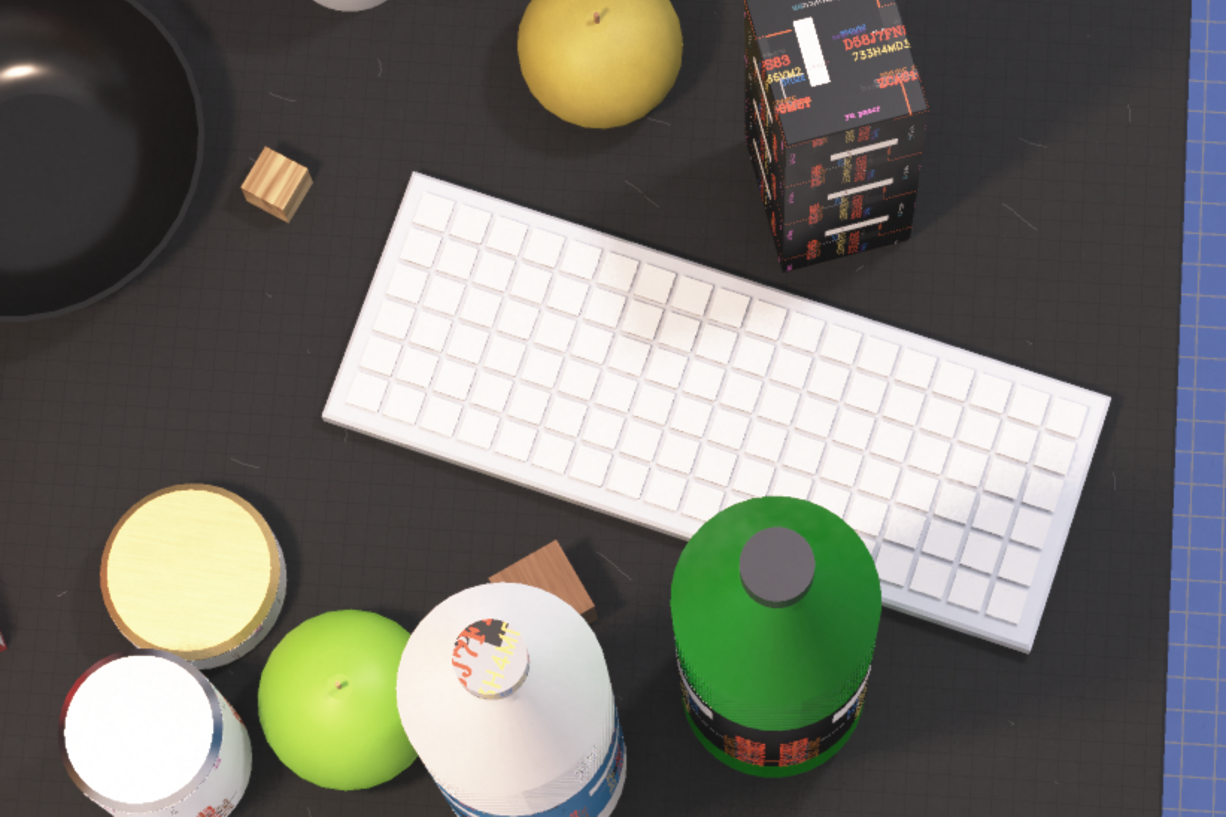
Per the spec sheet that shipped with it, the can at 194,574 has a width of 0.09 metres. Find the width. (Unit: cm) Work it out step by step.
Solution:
Real size ≈ 9.0 cm, as given
Answer: 9.0 cm
